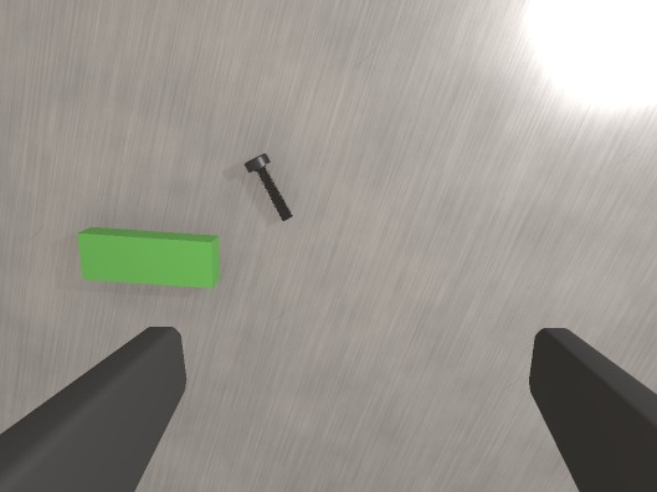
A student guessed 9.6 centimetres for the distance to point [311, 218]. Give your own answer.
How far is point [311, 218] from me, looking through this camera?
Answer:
about 31.2 centimetres
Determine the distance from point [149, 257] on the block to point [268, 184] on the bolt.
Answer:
about 9.1 centimetres
